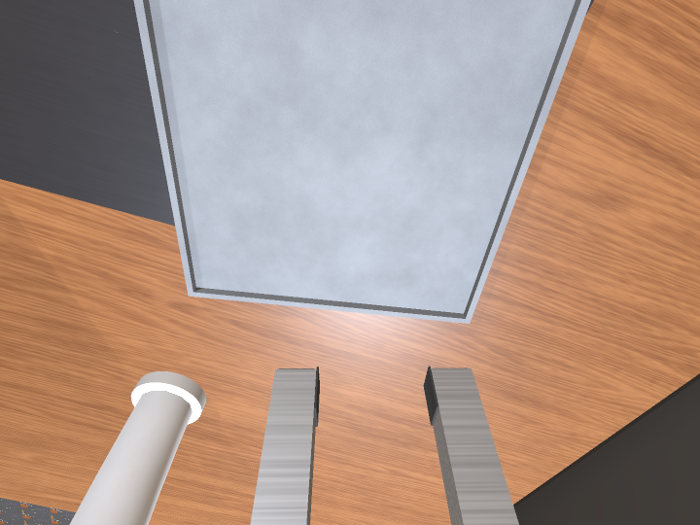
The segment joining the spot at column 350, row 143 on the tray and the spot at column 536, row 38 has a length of 14.8 cm.
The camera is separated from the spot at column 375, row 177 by 31.8 cm.
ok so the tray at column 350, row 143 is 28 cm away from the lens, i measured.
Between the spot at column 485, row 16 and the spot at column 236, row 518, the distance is 78.5 cm.
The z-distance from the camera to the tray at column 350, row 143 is 28 cm.
